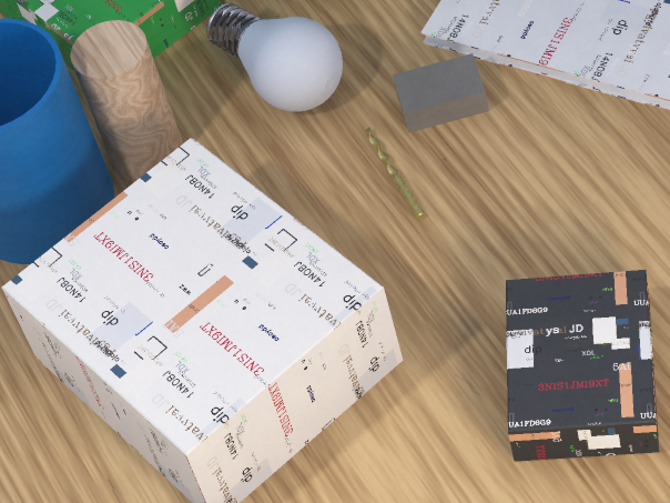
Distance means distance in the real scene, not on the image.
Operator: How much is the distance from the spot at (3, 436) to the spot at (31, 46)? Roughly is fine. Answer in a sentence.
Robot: It's about 0.2 meters.
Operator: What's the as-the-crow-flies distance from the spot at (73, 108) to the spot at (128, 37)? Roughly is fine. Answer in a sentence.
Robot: That's roughly 0.05 meters.
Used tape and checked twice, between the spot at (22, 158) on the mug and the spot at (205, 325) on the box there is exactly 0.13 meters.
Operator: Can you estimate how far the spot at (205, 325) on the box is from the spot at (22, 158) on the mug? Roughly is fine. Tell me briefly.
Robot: 0.13 meters
